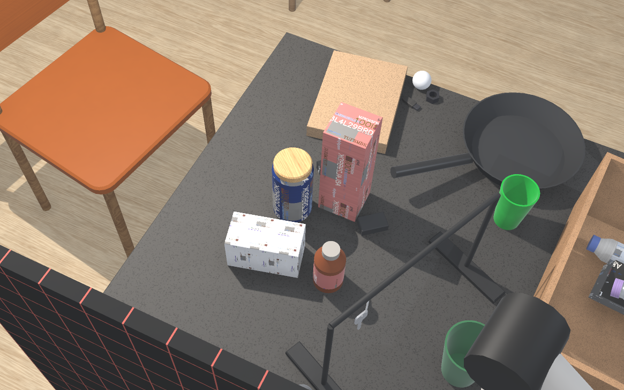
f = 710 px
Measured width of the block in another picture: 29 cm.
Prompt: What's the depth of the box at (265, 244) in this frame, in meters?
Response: That's 1.206 metres.

